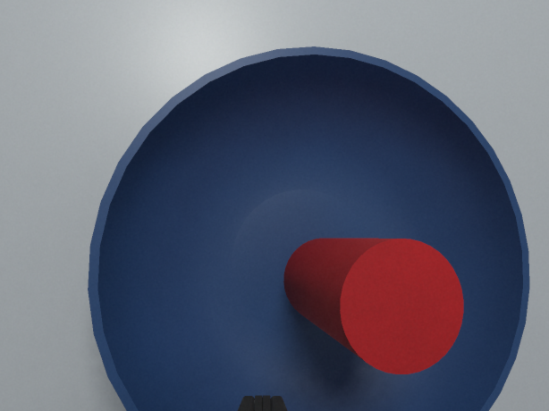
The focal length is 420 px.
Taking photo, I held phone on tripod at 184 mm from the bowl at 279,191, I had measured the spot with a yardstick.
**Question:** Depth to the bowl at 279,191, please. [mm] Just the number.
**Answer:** 184

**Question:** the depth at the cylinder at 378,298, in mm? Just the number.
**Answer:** 113

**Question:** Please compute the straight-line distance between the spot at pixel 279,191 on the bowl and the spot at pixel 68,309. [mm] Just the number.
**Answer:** 99

